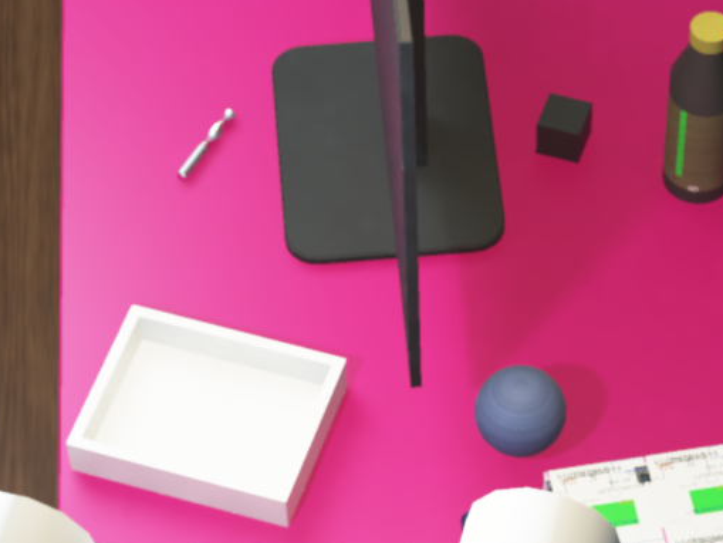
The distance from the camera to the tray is 224 cm.
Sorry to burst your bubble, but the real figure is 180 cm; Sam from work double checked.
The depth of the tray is 180 cm.
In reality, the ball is 5 cm wide.
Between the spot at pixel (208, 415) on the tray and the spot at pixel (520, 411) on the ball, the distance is 19 cm.
